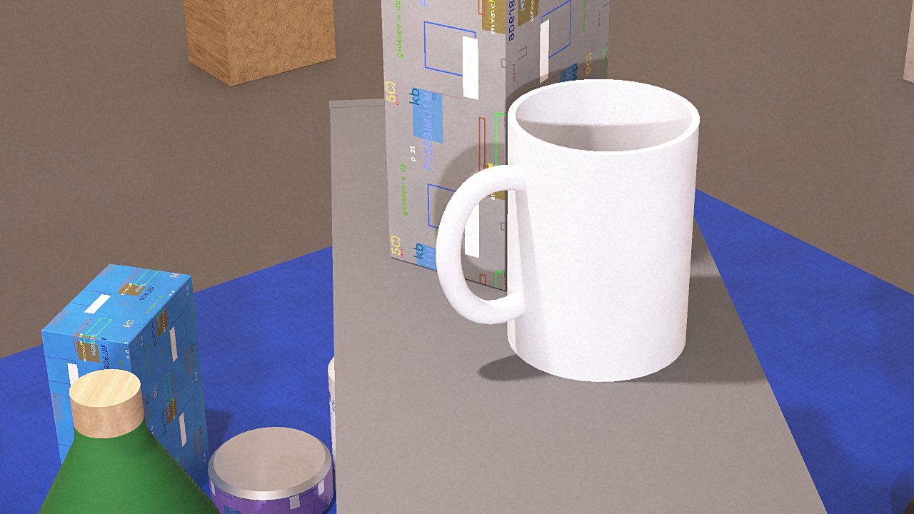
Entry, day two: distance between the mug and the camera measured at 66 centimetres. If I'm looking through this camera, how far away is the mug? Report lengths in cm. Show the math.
Depth = 66.0 cm (your figure)
No estimate is needed, so the answer is 66.0 cm.
